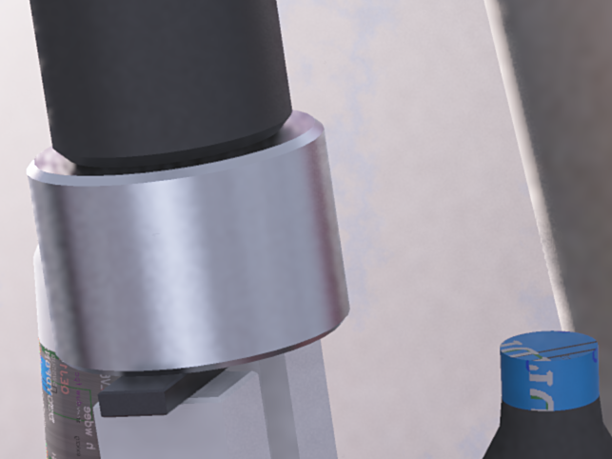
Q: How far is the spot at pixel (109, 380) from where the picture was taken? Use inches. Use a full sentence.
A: The camera sees the spot at pixel (109, 380) at a depth of 75.3 in.
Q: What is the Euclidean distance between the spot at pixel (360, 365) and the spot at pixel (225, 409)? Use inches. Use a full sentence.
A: The direct distance between the spot at pixel (360, 365) and the spot at pixel (225, 409) works out to 51.6 in.
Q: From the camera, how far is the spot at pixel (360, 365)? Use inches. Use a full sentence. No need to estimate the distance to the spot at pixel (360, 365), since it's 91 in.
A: The z-distance from the camera to the spot at pixel (360, 365) is 91 in.
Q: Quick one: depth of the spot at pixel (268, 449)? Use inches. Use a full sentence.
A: Along the camera's viewing axis, the spot at pixel (268, 449) is 40.3 in out.
